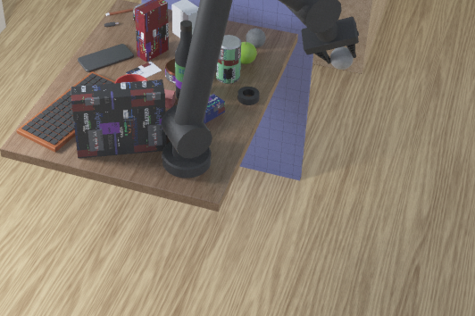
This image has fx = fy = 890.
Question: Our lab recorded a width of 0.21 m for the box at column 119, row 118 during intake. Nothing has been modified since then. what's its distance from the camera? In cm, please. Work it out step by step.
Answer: Real size = 21.0 cm, as given
Opposite edges: (74, 122), (163, 115)
Size in pixels = sqrt((163 - 74)^2 + (122 - 115)^2) = 89 px
Depth = focal length * real size / size in pixels = 890 * 21.0 / 89 = 210.0 cm
